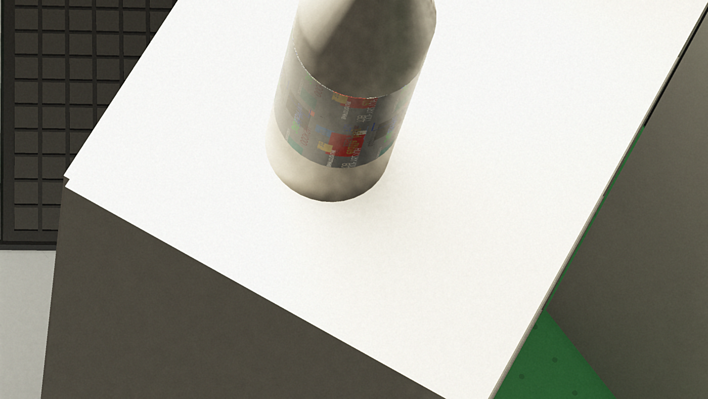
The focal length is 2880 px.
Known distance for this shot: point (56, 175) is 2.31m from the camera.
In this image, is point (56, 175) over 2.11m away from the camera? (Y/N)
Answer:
Y
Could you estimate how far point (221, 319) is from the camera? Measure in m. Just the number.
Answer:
1.6
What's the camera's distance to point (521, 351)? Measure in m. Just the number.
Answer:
2.33
